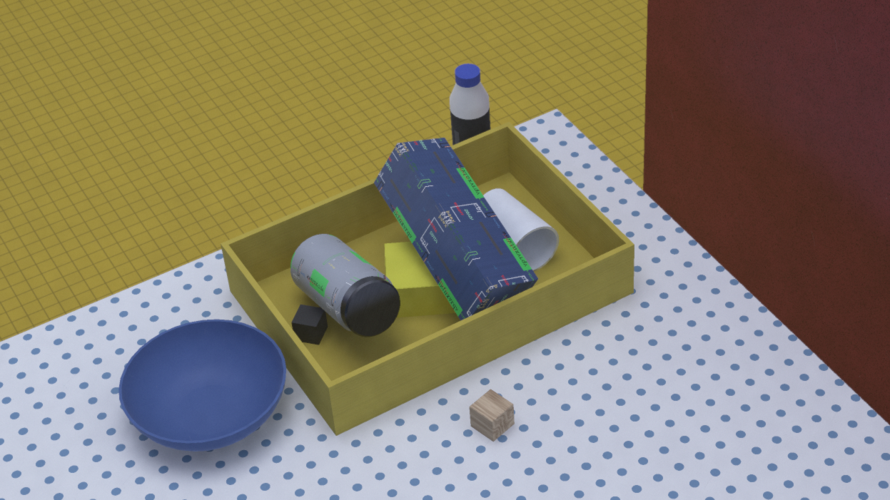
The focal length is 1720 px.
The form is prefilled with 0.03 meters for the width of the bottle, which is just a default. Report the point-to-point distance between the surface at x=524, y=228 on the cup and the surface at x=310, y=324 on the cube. 0.26 meters
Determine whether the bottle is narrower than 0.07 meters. yes
